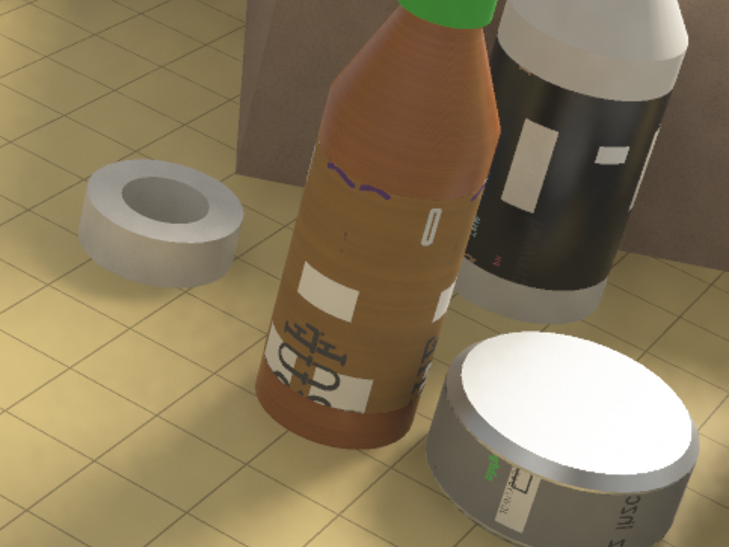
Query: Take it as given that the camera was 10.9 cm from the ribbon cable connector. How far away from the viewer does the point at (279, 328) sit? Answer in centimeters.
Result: ~70.3 cm.
